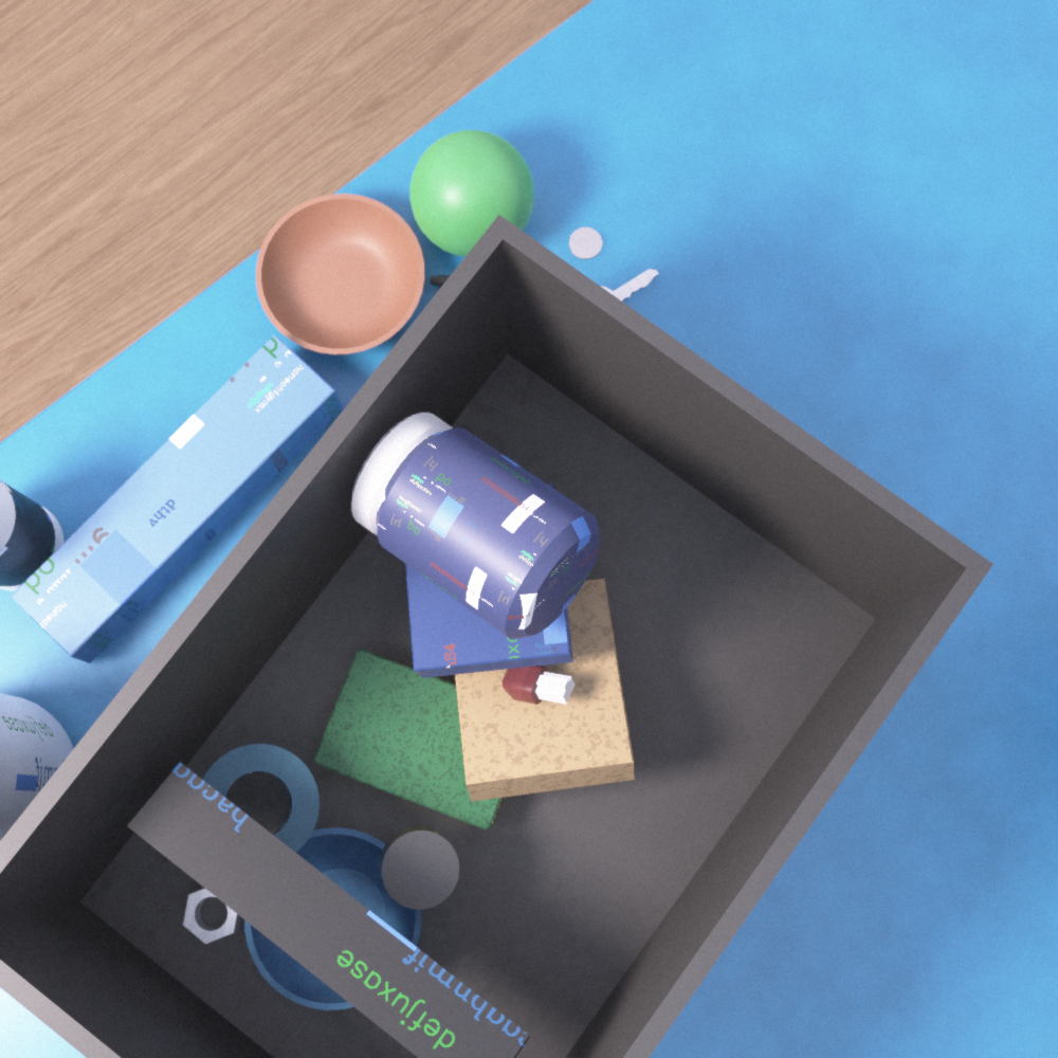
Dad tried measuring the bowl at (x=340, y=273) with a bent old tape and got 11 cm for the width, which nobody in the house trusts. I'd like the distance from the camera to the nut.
75.3 cm.
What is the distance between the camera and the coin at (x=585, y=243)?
83.5 cm.
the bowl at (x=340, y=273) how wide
9 cm.
